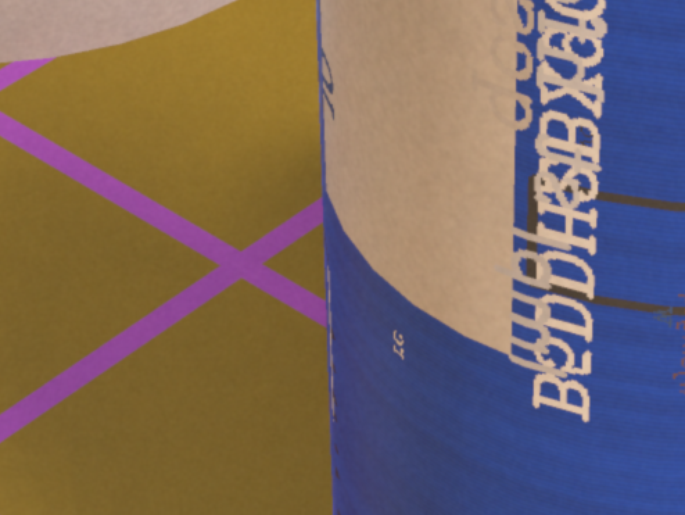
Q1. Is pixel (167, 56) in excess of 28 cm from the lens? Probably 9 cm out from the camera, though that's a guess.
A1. Yes

